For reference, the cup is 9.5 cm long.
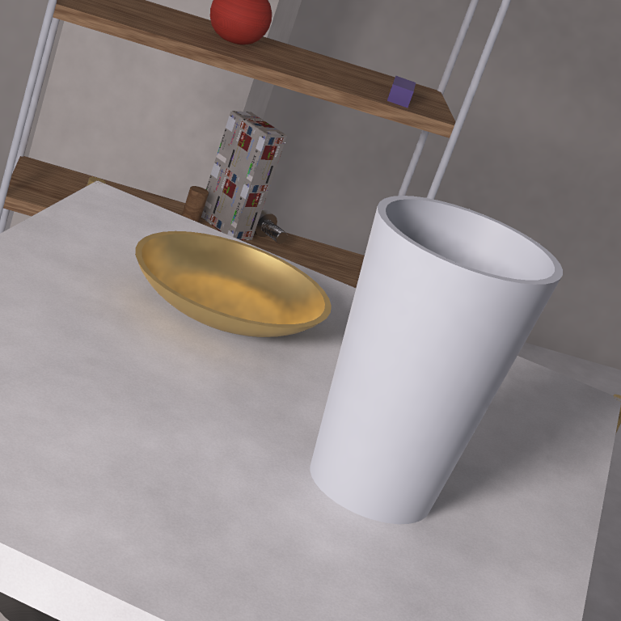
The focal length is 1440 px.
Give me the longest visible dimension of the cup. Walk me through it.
Actual size = 9.5 cm (as stated)
There's nothing to calculate: the length is 9.5 cm.
